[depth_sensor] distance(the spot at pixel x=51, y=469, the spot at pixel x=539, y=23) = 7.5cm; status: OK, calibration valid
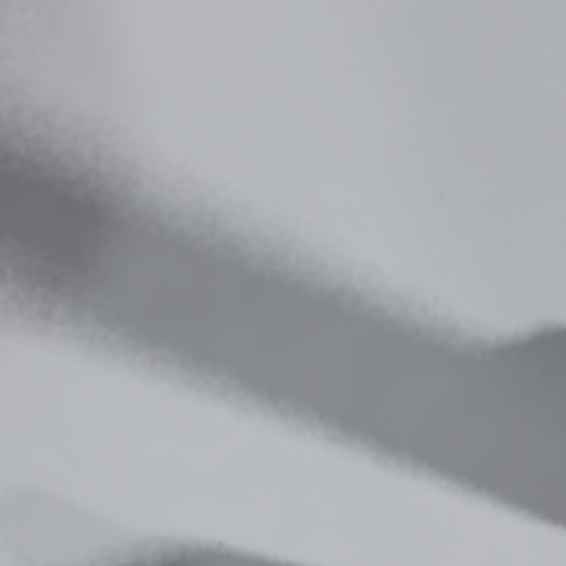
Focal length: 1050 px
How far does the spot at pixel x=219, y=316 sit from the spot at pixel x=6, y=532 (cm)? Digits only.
5.3

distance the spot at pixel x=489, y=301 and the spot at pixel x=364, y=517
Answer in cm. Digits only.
3.8

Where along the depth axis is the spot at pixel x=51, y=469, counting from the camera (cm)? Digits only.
11.9

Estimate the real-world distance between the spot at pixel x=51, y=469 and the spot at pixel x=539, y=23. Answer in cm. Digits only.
7.5

